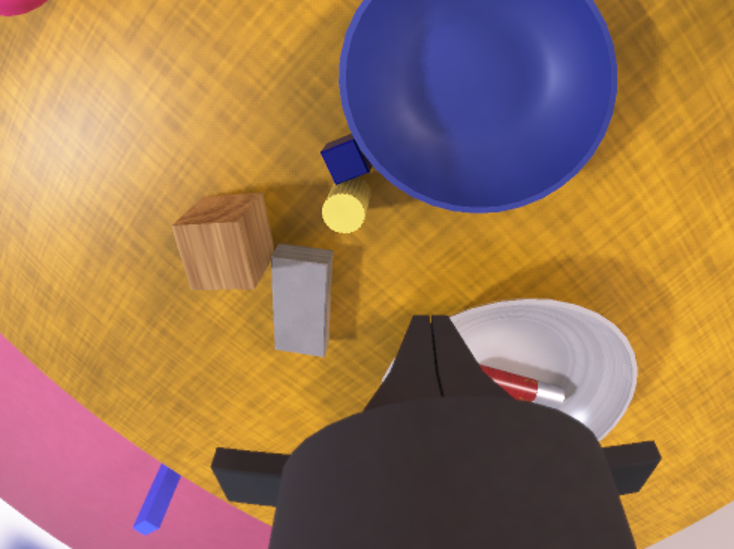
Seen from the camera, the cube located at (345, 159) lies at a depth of 214 mm.
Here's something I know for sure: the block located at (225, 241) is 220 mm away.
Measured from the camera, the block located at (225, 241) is 220 mm away.
